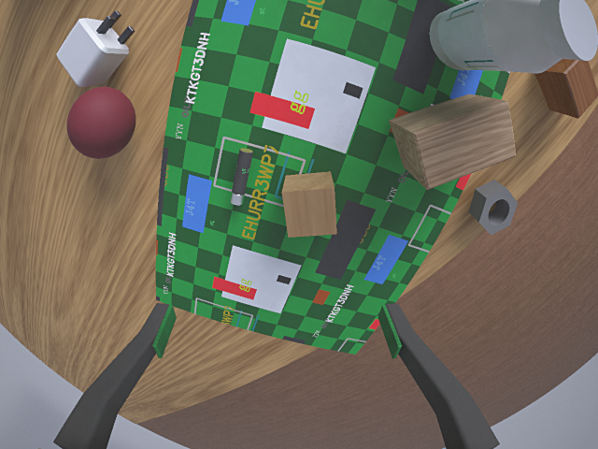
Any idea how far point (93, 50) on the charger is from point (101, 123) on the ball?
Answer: around 5.7 centimetres
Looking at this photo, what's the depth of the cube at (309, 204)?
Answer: around 18.5 centimetres
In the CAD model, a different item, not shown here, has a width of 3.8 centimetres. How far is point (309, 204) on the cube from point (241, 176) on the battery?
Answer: around 5.7 centimetres
